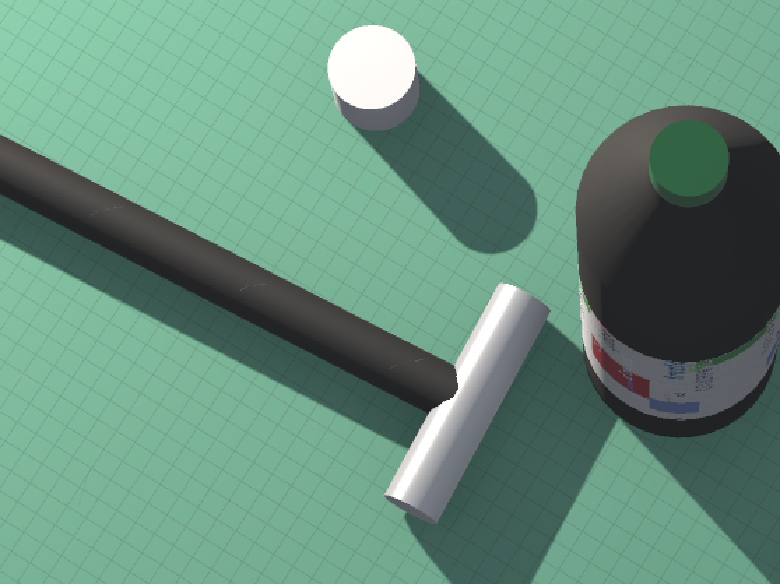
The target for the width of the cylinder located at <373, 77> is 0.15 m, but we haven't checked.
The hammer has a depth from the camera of 1.75 m.
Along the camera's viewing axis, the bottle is 1.5 m out.
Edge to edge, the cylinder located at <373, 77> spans 0.04 m.
